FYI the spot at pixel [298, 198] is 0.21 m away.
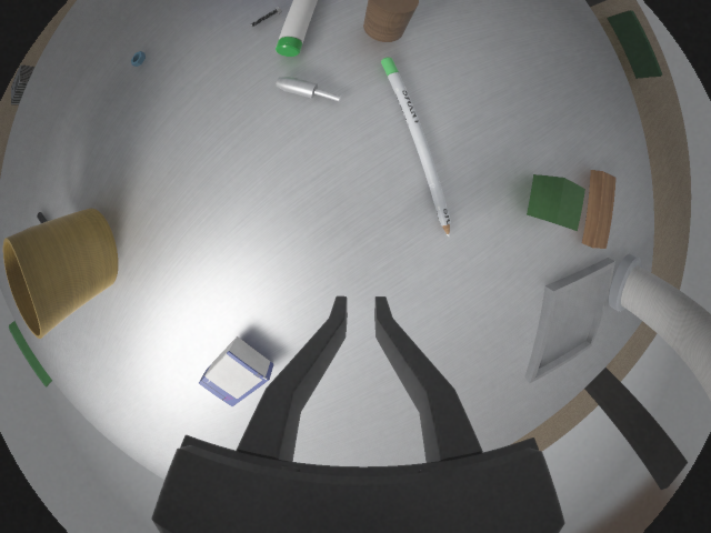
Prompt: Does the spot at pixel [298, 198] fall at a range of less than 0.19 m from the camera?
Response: no

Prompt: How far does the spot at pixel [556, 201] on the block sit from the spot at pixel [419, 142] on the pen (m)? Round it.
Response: 0.15 m

